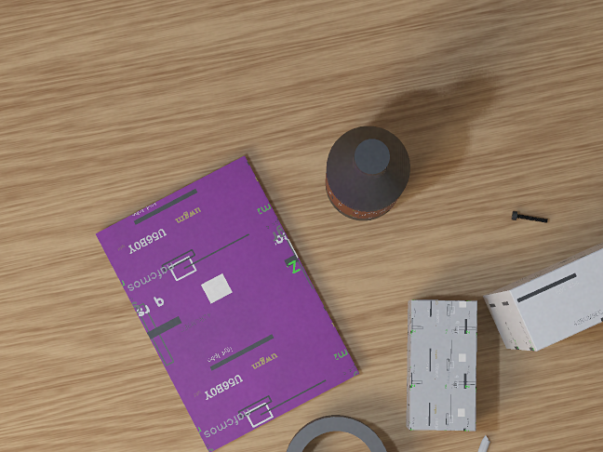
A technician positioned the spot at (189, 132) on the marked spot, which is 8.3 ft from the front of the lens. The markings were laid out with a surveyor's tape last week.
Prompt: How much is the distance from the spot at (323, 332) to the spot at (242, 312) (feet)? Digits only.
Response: 0.3

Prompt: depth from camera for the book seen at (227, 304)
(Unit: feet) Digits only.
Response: 8.2

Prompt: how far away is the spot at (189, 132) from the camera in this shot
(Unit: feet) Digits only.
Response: 8.3

